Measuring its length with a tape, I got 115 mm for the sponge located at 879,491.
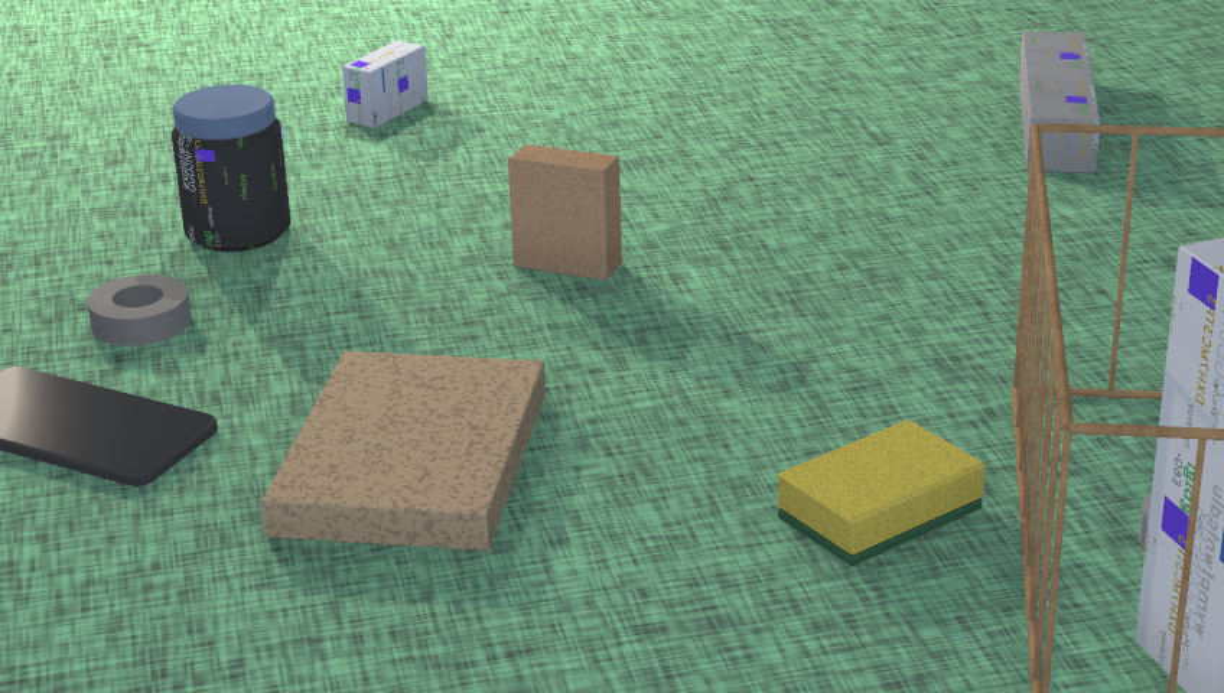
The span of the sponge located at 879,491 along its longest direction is 115 mm.
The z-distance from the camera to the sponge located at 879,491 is 1250 mm.
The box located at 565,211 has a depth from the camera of 1567 mm.
